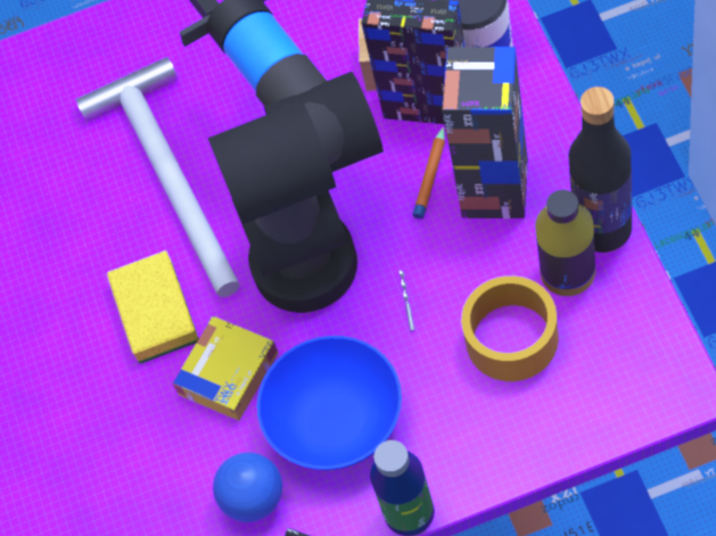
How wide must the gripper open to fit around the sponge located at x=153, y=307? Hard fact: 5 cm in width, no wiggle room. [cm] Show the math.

Actual size = 5.0 cm (from the question)
Answer: 5.0 cm
